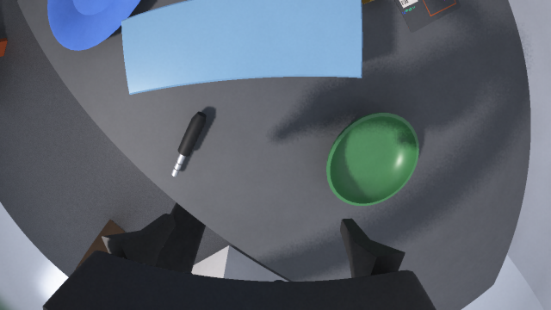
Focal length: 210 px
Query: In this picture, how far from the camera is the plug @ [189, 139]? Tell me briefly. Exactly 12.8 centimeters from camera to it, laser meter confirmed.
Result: 12.8 centimeters, as you mentioned.
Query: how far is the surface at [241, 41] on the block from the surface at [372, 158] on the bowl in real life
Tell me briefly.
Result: It comes to 11.8 centimeters.
